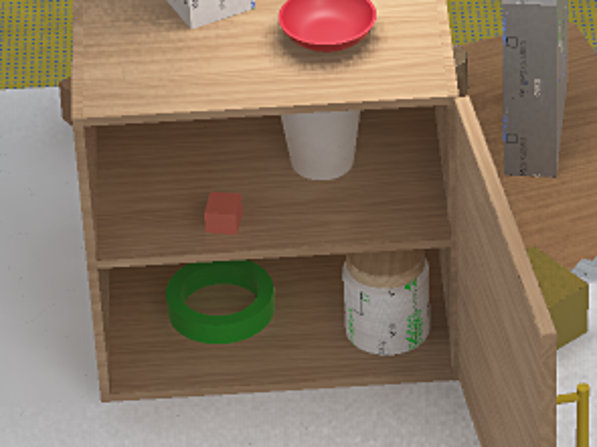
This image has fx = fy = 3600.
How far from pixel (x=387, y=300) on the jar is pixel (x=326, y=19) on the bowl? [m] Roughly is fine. About 0.3m
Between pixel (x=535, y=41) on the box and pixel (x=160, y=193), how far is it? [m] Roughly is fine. About 0.4m
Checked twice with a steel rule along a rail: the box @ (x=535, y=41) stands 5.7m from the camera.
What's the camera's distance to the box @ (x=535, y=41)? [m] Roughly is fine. 5.7m
